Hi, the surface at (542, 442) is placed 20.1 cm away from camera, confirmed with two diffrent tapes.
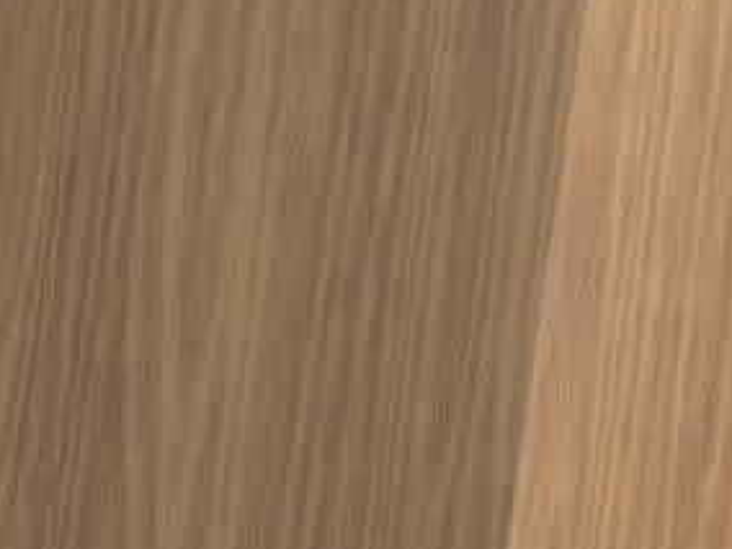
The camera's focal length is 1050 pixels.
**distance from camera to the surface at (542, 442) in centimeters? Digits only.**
20.1

